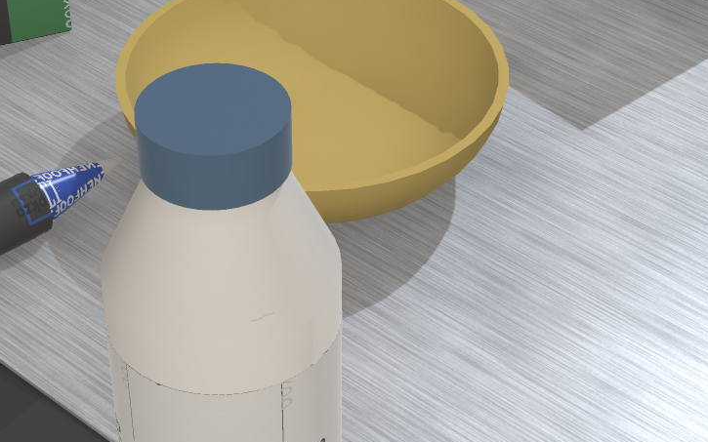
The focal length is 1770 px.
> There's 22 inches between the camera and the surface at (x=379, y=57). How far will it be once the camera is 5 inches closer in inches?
17 inches.
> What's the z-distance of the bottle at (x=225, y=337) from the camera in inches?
About 13.5 inches.
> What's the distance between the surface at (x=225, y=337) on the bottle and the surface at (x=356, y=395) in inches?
About 4.8 inches.
